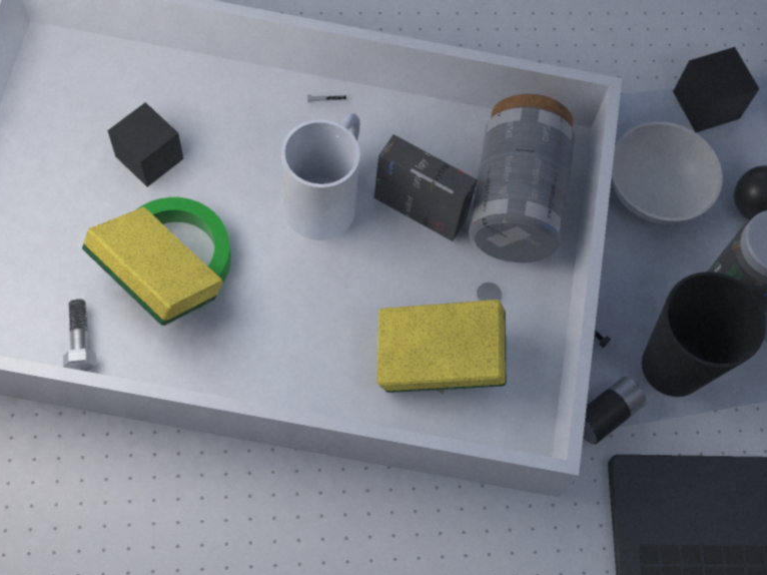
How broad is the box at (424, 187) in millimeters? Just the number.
94
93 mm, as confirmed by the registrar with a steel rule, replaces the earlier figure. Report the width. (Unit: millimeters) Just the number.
93
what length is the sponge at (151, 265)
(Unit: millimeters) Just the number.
107
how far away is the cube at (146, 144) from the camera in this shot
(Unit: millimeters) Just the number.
993
